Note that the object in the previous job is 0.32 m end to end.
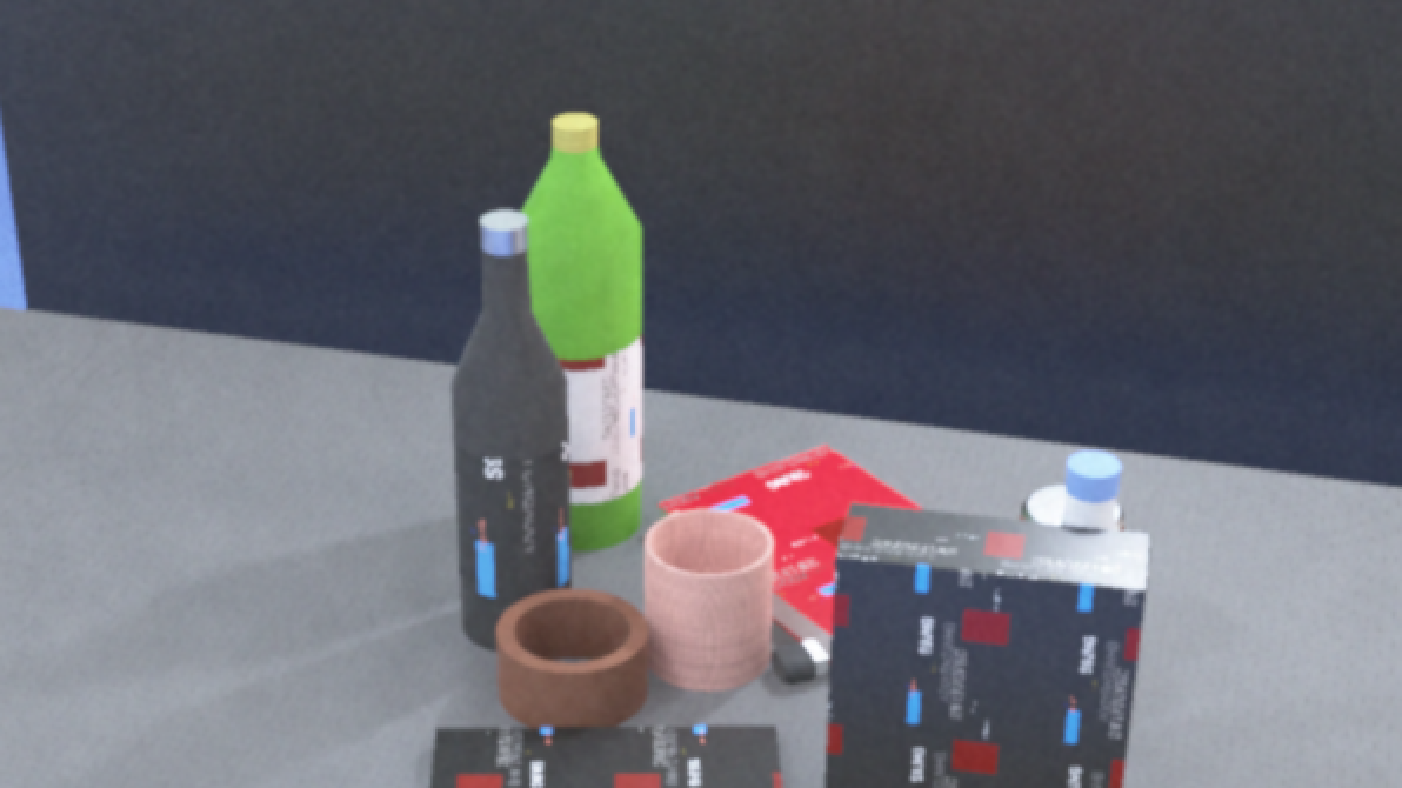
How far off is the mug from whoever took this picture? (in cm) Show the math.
True size ≈ 12.2 cm
Endpoints: (709, 511), (709, 690)
Apparent size = 690 − 511 = 179 px
Focal length ≈ 2520 px
Depth = focal length × true size / apparent size = 2520 × 12.2 / 179 = 171.8 cm
